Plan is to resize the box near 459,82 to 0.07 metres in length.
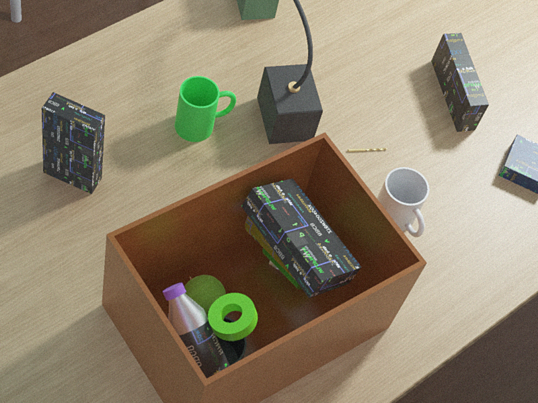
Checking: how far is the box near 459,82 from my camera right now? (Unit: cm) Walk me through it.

Real size ≈ 18.5 cm
Opposite edges: (442, 34), (476, 127)
Apparent size = √((476 − 442)² + (127 − 34)²) = 99 px
Focal length ≈ 1090 px
Distance from the camera = focal length × real size / apparent size = 1090 × 18.5 / 99 = 203.7 cm
